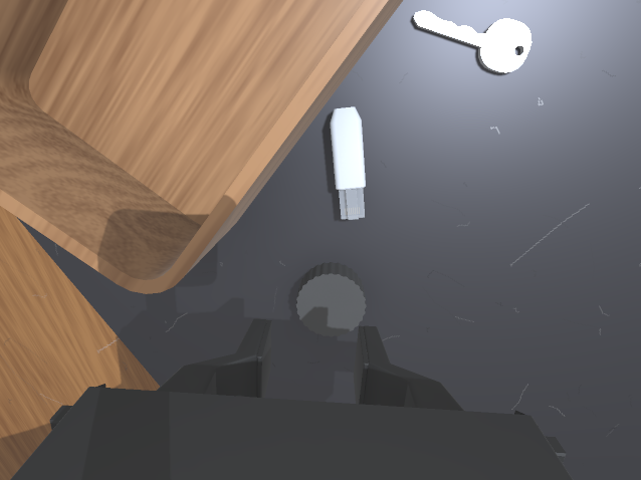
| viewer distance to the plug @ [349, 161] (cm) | 18 |
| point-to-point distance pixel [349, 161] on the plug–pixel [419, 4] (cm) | 7 |
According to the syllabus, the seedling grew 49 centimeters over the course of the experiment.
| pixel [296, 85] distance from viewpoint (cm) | 18 |
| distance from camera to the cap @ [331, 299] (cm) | 19 |
